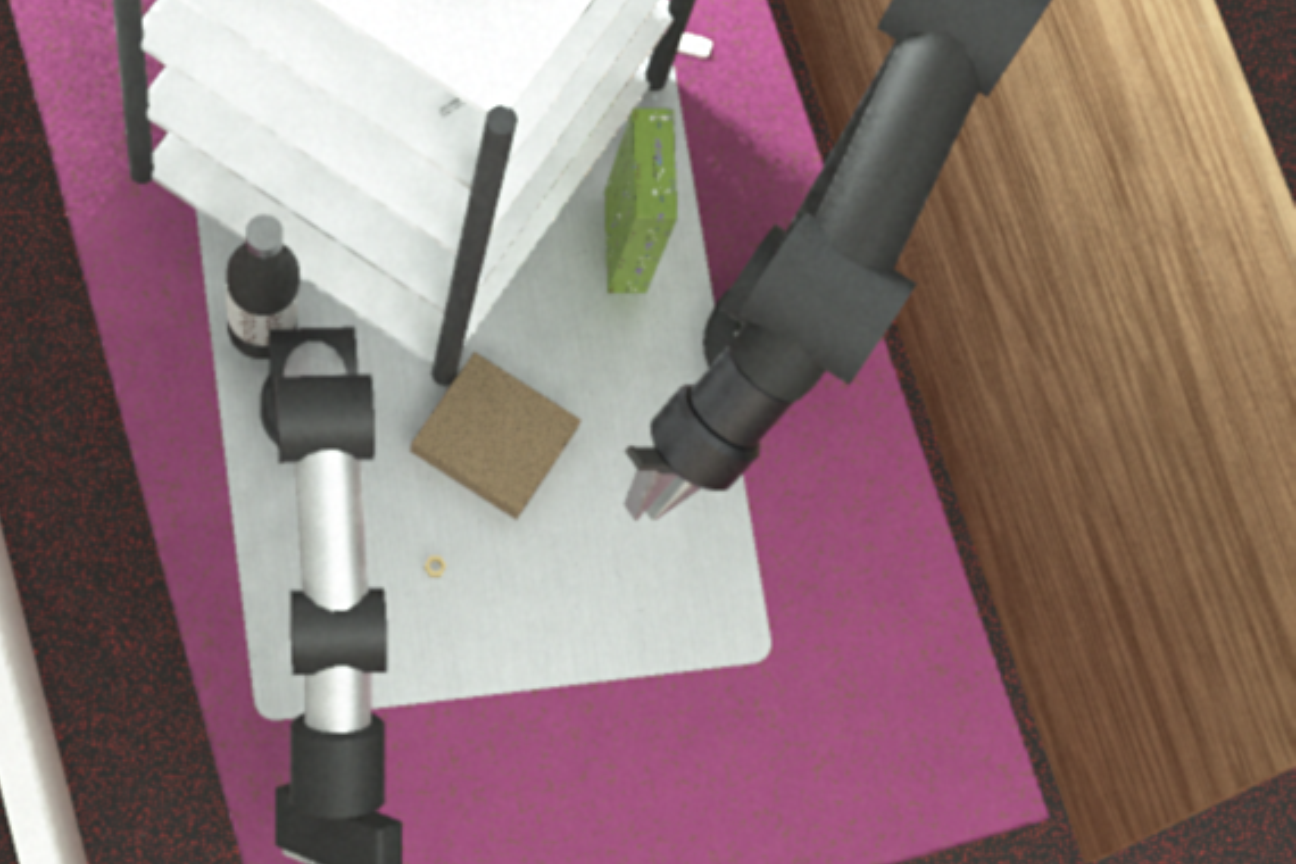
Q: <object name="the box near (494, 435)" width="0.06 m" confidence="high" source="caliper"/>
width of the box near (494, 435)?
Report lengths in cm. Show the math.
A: Actual size ≈ 6.0 cm, as given
There's nothing to calculate: the width is 6.0 cm.
